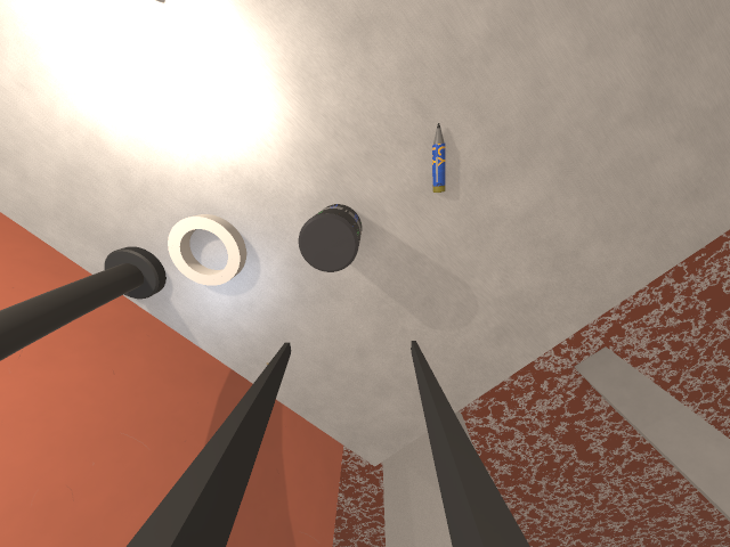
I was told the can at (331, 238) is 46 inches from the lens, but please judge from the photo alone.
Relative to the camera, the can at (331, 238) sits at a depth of 12.4 inches.
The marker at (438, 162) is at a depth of 14.4 inches.
